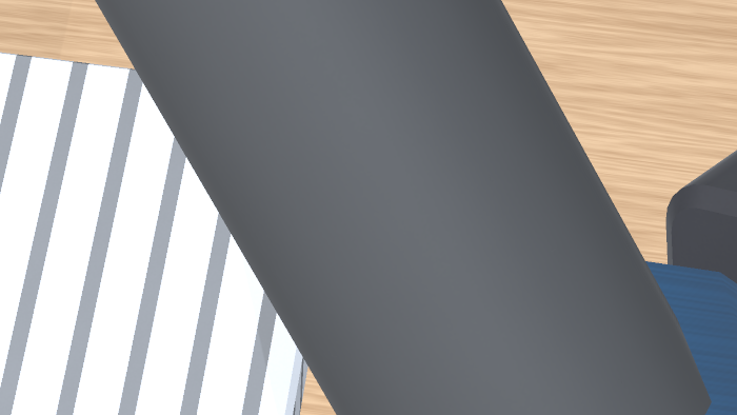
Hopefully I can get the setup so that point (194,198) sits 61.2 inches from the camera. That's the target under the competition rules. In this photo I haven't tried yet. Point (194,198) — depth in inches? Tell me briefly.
47.3 inches from the camera.
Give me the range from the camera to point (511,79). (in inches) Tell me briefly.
Roughly 31 inches.
